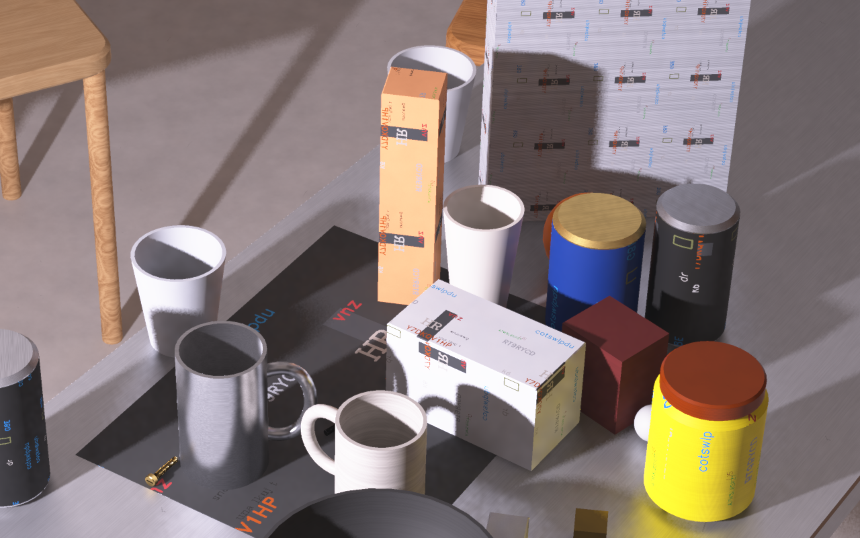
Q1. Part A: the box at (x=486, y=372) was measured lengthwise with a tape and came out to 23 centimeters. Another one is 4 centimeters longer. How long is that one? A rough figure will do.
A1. Going by the figure you gave, it's 27 centimeters.

